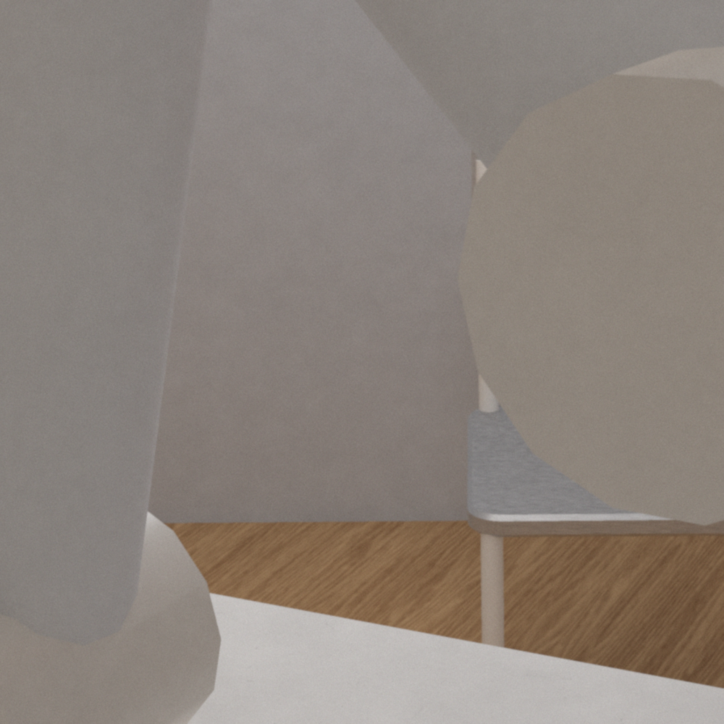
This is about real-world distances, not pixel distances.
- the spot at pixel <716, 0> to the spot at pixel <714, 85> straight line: 0.06 meters
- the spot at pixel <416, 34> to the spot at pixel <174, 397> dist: 3.08 meters
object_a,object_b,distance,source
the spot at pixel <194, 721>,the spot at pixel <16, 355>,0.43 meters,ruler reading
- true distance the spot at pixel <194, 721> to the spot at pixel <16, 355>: 0.43 meters
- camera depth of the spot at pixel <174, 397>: 3.57 meters
